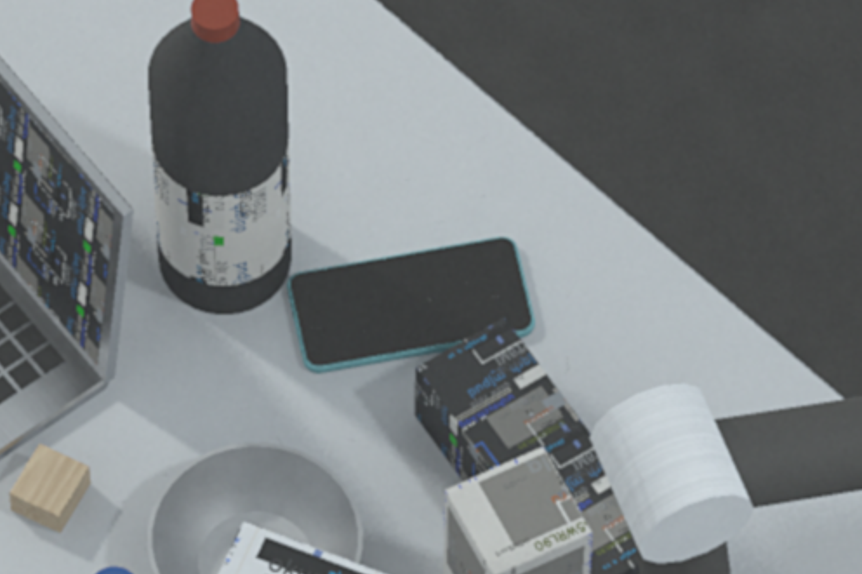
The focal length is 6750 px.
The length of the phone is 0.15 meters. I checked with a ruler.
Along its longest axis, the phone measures 0.15 meters.
